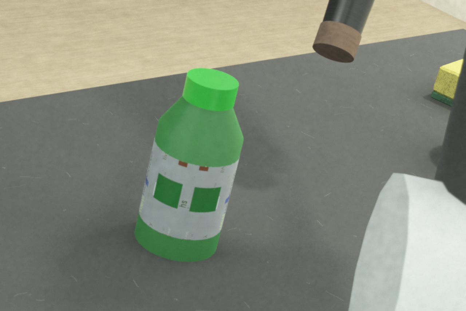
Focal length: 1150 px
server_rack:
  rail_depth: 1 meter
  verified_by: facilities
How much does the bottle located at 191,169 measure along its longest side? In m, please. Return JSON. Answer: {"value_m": 0.114}
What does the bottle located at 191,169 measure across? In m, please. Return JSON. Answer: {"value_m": 0.05}
